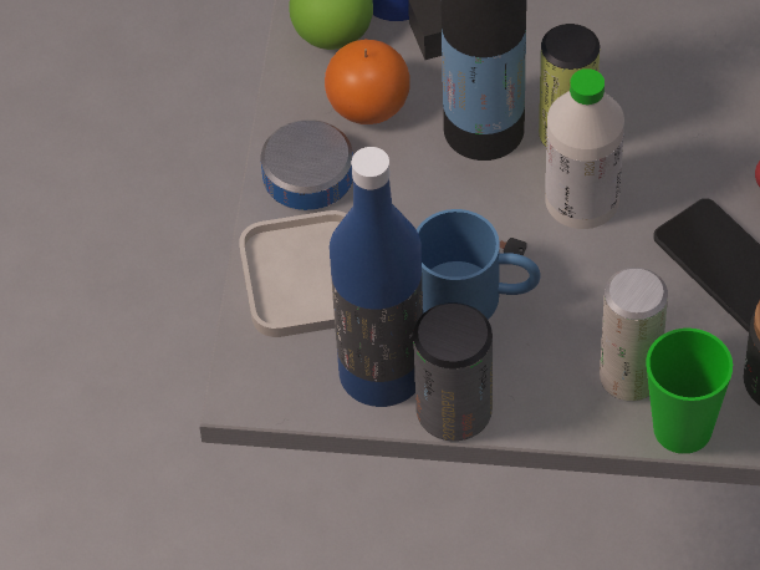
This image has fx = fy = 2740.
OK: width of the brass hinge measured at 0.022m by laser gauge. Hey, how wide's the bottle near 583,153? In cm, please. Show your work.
Distance from the camera ≈ 242.5 cm
Opposite edges: (546, 146), (622, 150)
Size in pixels = √((622 - 546)² + (150 - 146)²) = 76 px
True size = distance from the camera · size in pixels / focal length = 242.5 · 76 / 2740 = 6.7 cm
